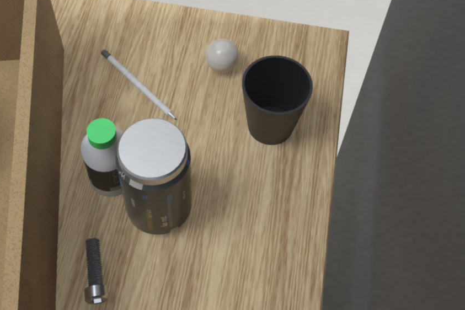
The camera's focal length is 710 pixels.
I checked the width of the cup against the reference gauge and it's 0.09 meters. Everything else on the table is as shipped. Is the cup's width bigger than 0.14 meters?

no

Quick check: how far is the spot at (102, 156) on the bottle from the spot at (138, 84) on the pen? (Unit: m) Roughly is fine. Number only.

0.19

